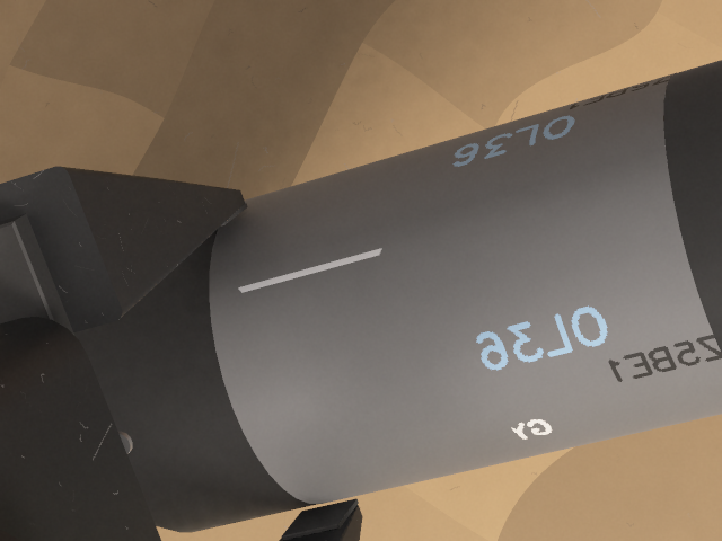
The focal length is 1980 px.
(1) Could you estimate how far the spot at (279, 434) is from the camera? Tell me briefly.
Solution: Around 18 inches.
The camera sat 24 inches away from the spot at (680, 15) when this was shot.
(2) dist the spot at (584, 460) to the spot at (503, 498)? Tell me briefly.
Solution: It comes to 1 inch.
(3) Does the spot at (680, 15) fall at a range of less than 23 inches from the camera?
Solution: No.
